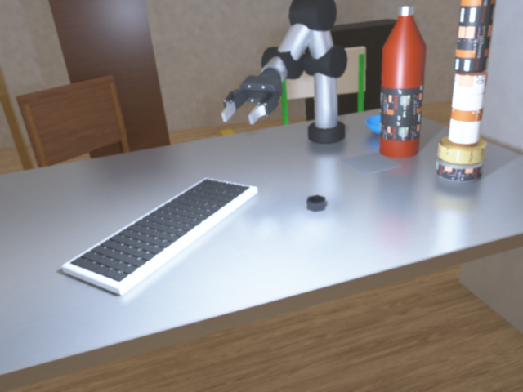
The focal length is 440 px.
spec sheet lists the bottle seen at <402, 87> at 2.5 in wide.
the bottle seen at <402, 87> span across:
2.5 in.
